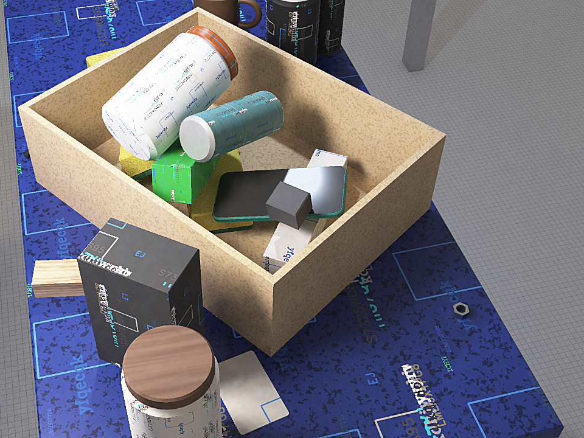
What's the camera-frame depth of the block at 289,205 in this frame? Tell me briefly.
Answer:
It's about 0.888 m away.
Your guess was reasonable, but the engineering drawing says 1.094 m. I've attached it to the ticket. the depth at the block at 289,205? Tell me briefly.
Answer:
You said it's 1.094 m.
